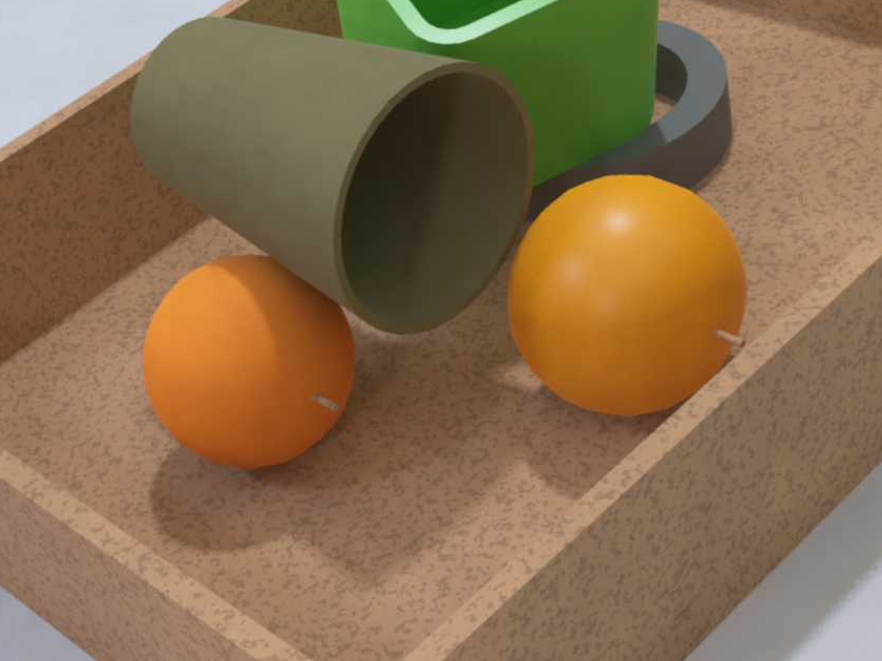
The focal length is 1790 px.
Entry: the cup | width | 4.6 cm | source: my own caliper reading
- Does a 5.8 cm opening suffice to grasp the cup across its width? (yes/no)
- Yes.
